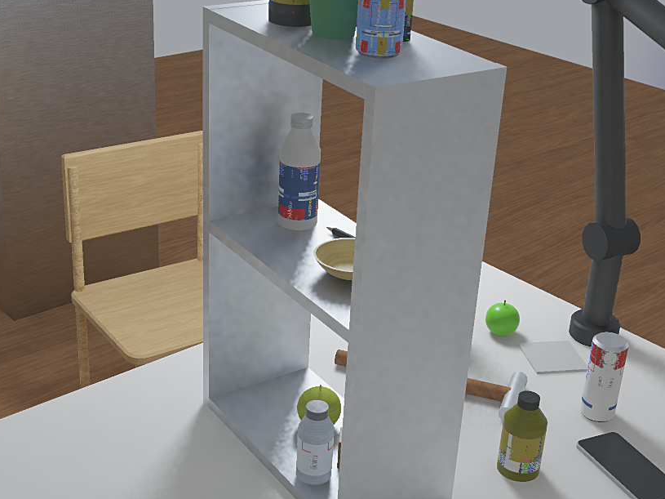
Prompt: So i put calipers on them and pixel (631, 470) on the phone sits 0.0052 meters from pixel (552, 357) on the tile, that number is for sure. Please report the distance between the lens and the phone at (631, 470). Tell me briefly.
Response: About 1.53 meters from the camera.

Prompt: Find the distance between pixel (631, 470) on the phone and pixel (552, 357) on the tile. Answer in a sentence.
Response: That 0.0052 meters doesn't fit this picture. I'd estimate 0.31 meters.

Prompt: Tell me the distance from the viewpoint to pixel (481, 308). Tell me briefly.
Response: Depth: 1.96 meters.

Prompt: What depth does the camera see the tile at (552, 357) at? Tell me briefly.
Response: Somewhere near 1.8 meters.

